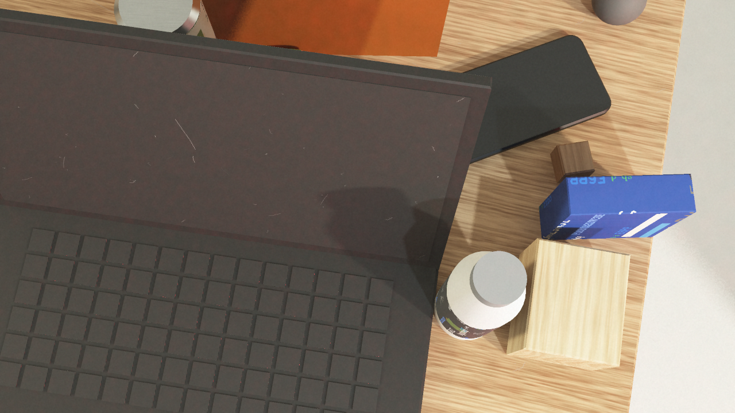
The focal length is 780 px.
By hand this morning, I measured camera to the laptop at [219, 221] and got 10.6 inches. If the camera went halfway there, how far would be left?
5.3 inches

